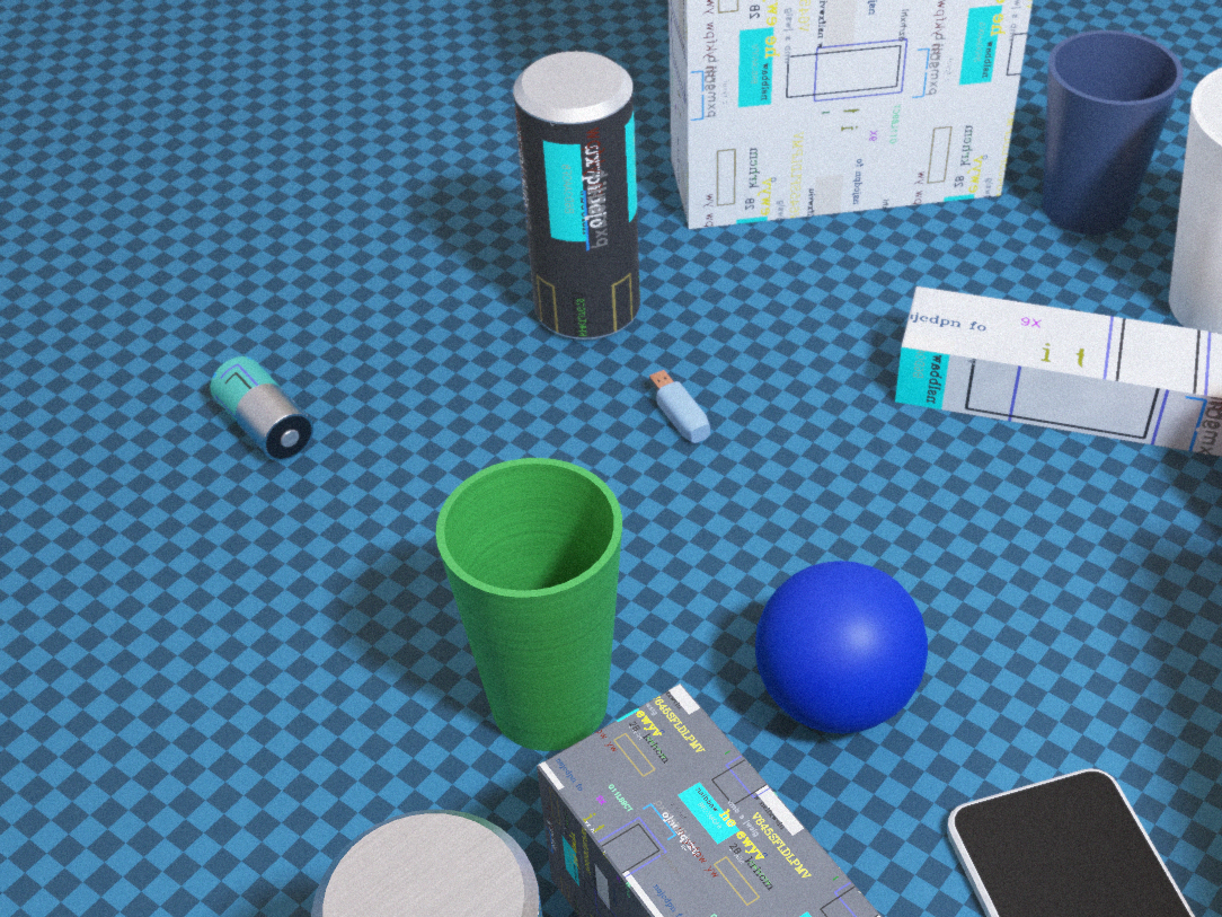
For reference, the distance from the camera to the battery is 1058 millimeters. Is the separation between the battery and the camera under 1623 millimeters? Yes
